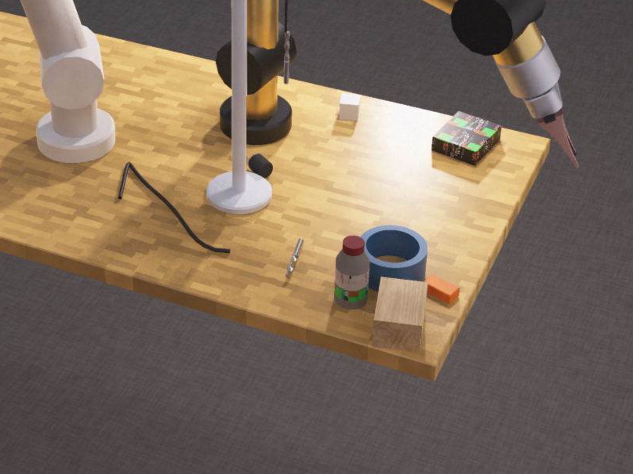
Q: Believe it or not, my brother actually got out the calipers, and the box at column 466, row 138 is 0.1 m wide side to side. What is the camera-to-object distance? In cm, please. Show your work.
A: True size = 10.0 cm (as stated)
Opposite edges: (440, 129), (492, 147)
Apparent size = sqrt((492 - 440)^2 + (147 - 129)^2) = 55 px
Focal length ≈ 1550 px
Depth = focal length * true size / apparent size = 1550 * 10.0 / 55 = 281.8 cm
